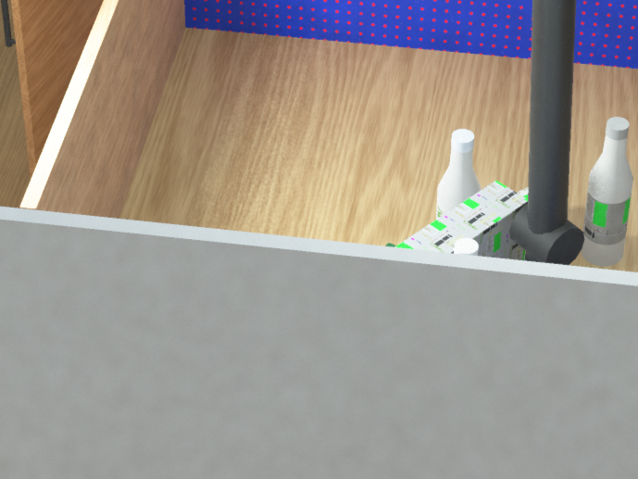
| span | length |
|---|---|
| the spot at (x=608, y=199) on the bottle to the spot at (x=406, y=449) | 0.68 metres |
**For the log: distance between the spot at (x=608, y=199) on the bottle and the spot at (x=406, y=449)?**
0.68 metres.

